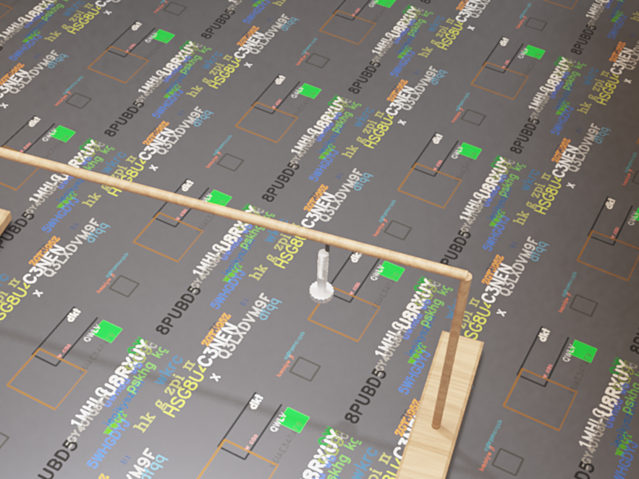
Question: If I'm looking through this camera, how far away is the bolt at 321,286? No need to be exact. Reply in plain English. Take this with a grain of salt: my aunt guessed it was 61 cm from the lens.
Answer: I'd say 67 cm.

